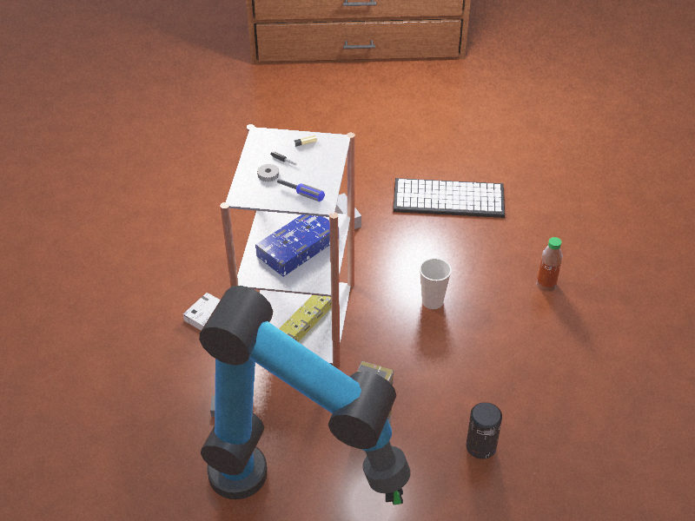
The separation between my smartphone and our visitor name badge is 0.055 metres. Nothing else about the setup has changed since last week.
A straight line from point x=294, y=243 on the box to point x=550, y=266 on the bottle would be 0.7 metres long.
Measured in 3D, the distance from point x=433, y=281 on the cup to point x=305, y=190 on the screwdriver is 0.5 metres.
